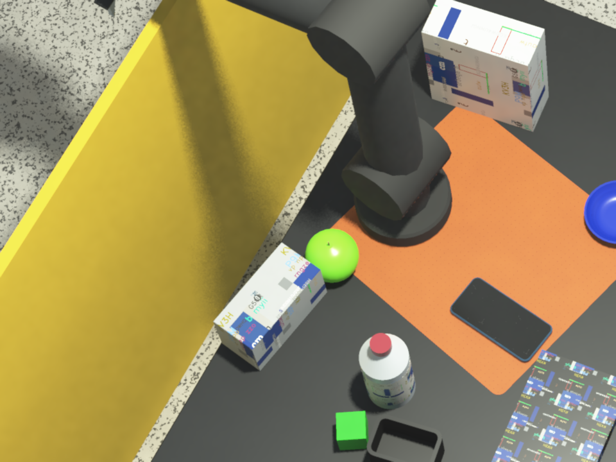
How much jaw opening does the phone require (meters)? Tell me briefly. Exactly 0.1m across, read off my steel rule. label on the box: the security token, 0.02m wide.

0.1m, as you mentioned.

